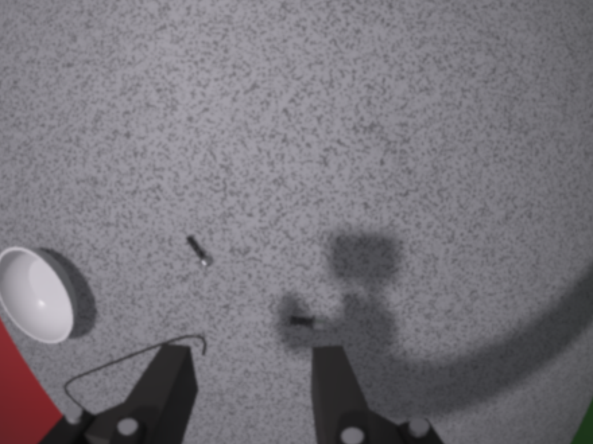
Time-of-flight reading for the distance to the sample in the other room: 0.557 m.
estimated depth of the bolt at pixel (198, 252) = 0.271 m
